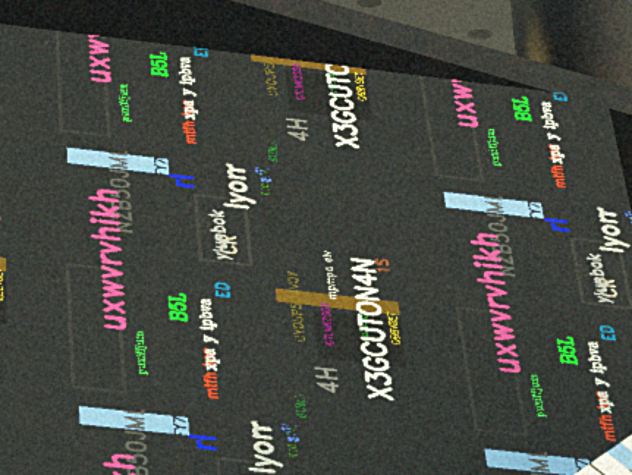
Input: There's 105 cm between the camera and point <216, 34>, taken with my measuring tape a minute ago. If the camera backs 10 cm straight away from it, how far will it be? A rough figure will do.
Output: That comes to 115 cm.
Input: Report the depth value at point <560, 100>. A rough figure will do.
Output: Depth: 91 cm.
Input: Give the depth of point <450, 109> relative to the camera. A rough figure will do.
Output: That's 90 cm.
